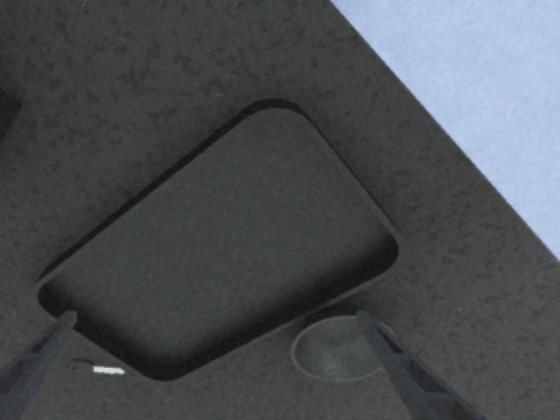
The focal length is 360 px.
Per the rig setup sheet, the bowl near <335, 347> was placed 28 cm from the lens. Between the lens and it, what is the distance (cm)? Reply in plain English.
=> Using the given value, 28cm.
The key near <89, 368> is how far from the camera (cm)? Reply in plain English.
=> It's 27.6cm away.
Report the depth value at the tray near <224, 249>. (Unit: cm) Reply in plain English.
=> 22cm from the camera.
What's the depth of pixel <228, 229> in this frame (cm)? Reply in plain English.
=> That's 21.2cm.
